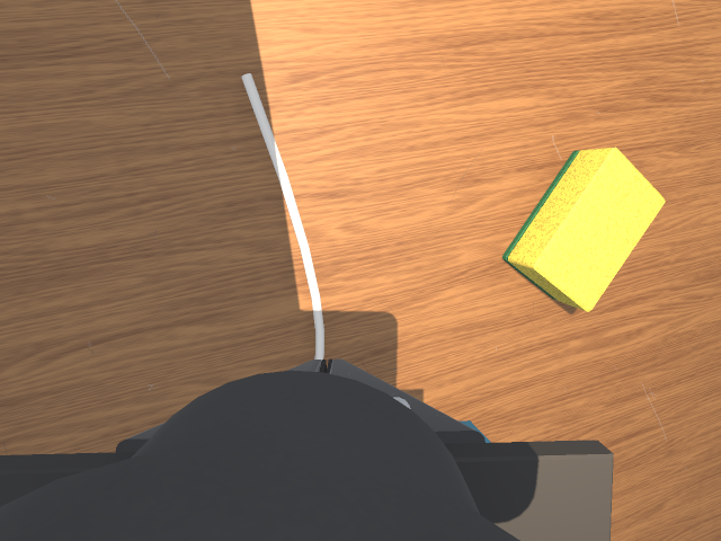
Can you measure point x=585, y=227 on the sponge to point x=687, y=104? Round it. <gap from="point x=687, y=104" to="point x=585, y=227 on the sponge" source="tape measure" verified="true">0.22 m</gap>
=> 0.22 m
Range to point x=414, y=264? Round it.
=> 0.43 m
